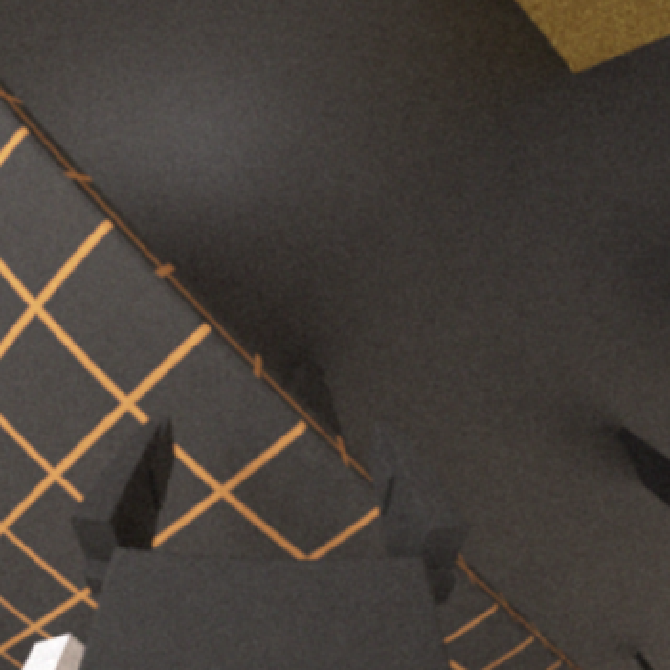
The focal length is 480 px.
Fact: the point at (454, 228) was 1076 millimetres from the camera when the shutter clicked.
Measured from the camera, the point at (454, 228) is 1076 millimetres away.
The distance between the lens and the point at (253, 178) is 995 millimetres.
